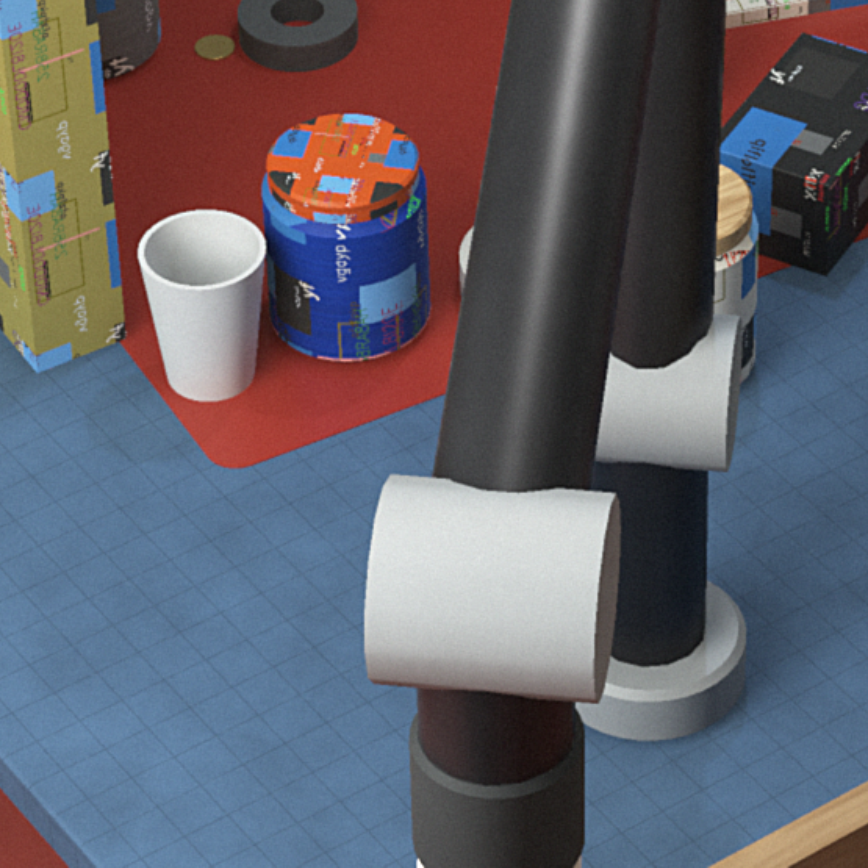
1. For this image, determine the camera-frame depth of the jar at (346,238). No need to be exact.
About 2.4 meters.
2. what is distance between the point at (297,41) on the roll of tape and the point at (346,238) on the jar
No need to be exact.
~0.3 meters
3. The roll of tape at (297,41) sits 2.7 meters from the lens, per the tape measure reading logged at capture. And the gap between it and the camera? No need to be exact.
The depth is 2.7 meters.
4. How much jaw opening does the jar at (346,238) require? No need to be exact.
0.1 meters wide.
